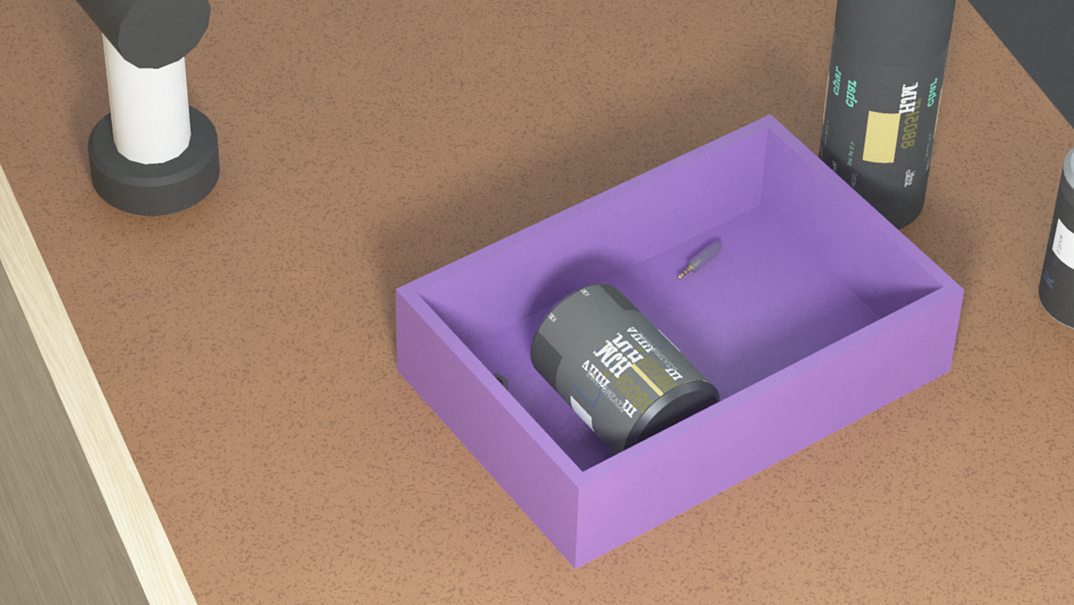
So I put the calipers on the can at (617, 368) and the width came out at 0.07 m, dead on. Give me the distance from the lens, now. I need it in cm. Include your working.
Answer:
True size = 7.0 cm (your figure)
Opposite edges: (575, 411), (660, 331)
Size in pixels = √((660 - 575)² + (411 - 331)²) = 117 px
Focal length ≈ 2960 px
Distance from the camera = focal length · true size / size in pixels = 2960 · 7.0 / 117 = 177.1 cm
